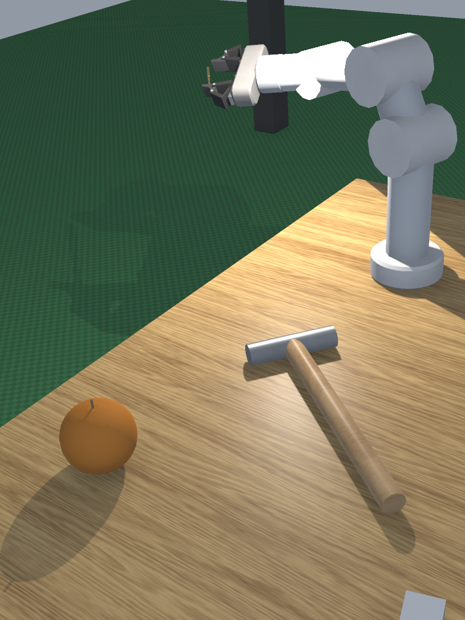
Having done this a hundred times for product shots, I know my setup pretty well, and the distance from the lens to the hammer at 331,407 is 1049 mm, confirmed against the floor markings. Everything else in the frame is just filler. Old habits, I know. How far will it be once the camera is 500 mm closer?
549 mm
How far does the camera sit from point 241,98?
1615 mm
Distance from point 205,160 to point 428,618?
3399 mm
